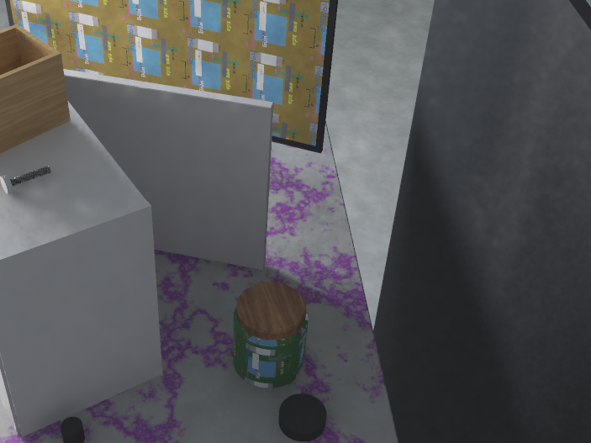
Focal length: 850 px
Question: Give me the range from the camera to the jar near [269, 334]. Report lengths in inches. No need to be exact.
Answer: About 38 inches from the camera.

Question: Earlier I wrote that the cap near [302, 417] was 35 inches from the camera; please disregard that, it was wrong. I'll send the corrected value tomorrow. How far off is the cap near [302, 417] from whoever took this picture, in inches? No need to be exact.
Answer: 38 inches from the camera.

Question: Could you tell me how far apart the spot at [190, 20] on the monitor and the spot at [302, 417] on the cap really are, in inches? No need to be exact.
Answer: Close to 22 inches.

